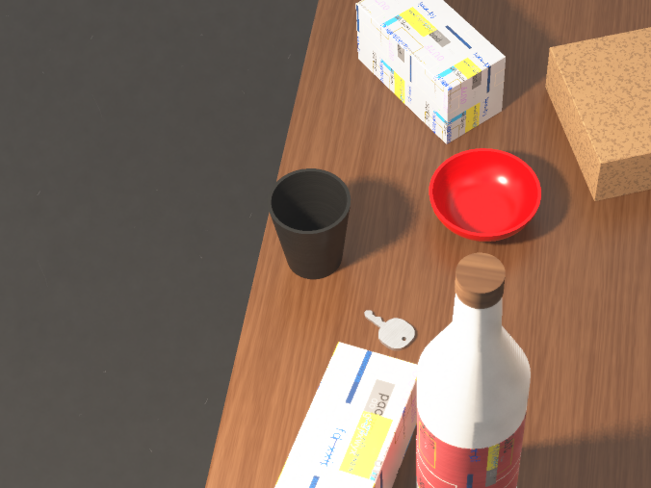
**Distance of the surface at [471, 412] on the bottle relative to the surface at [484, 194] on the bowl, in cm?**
38.3 centimeters

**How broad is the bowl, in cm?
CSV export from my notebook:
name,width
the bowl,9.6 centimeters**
9.6 centimeters

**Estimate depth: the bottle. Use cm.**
96.4 centimeters

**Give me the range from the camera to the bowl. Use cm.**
130.2 centimeters

